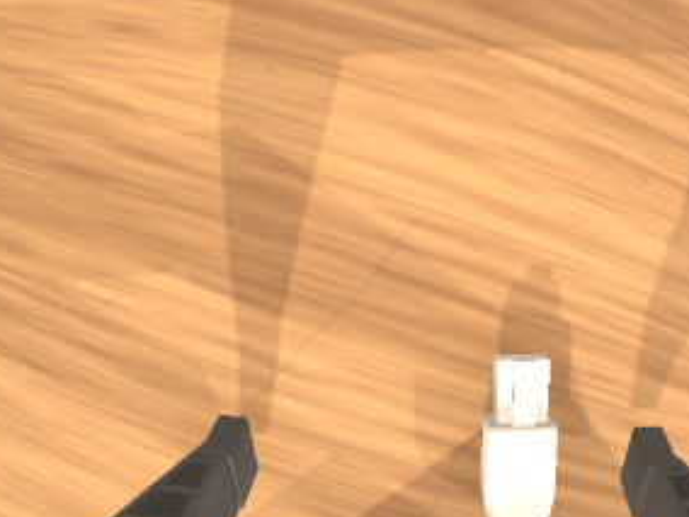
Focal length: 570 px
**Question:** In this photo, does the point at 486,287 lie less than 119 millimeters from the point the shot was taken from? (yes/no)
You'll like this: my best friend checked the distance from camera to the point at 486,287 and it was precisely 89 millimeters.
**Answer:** yes

